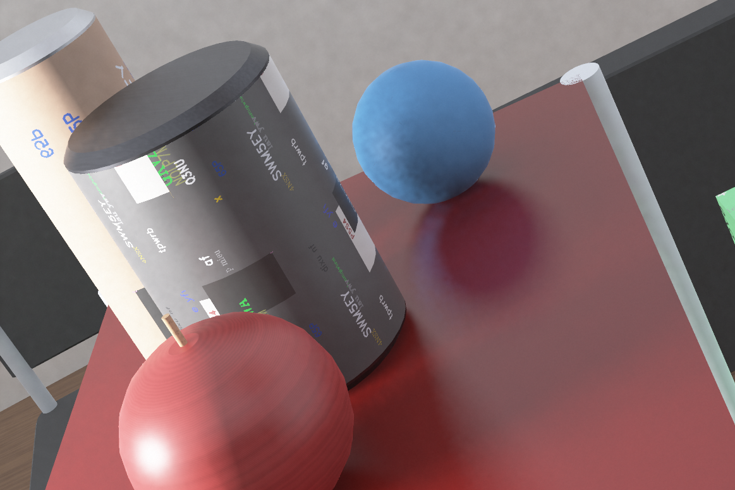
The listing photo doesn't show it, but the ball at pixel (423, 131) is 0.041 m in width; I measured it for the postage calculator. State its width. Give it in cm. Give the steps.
Actual size ≈ 4.1 cm (your figure)
There's nothing to calculate: the width is 4.1 cm.
